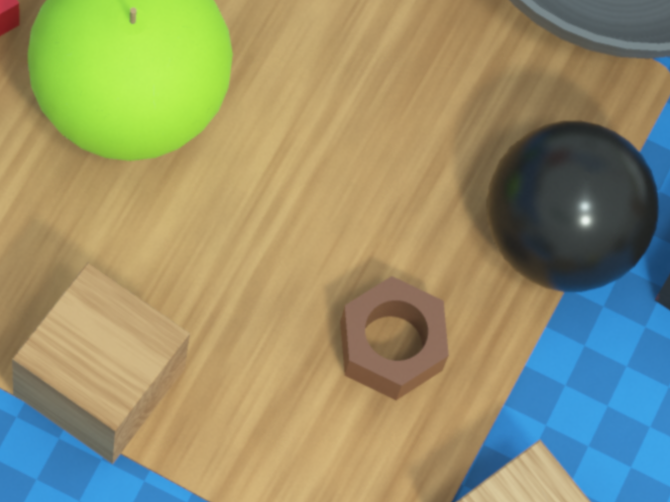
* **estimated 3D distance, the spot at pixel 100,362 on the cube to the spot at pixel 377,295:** 116 mm.
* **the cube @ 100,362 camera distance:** 1143 mm.
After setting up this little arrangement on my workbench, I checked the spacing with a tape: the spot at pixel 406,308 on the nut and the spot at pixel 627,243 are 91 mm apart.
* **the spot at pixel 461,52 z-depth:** 1252 mm.
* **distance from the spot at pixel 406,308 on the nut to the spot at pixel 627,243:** 91 mm.
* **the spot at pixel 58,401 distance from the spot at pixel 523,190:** 193 mm.
